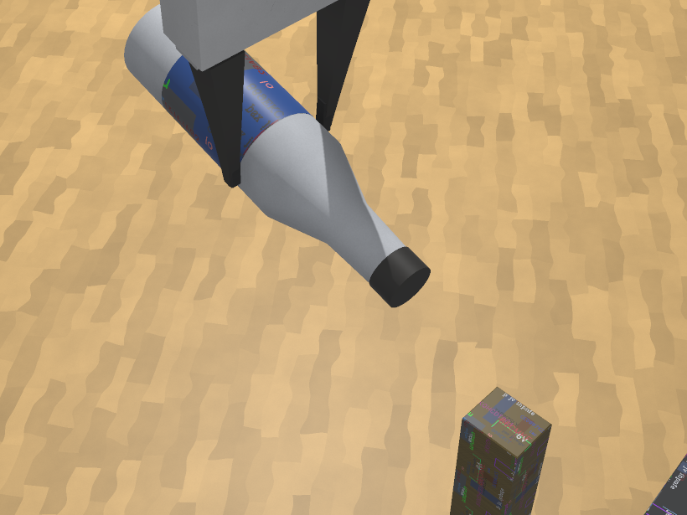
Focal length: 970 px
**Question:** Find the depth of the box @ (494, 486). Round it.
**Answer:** 0.66 meters

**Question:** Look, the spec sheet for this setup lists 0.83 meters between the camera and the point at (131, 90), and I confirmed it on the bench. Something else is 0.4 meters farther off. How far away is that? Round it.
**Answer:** 1.23 meters

